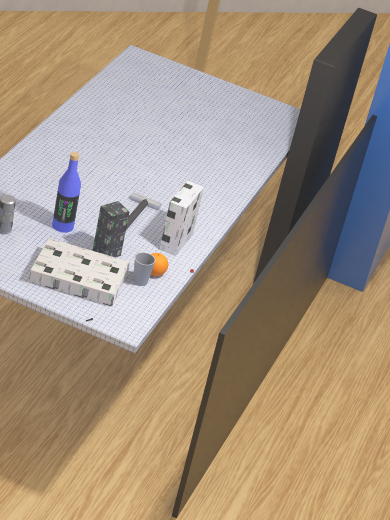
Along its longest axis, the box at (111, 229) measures 0.6 ft.
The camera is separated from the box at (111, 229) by 15.5 ft.
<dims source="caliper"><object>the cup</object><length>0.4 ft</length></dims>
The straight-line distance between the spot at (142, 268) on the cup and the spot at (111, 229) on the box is 0.6 ft.
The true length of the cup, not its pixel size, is 0.4 ft.
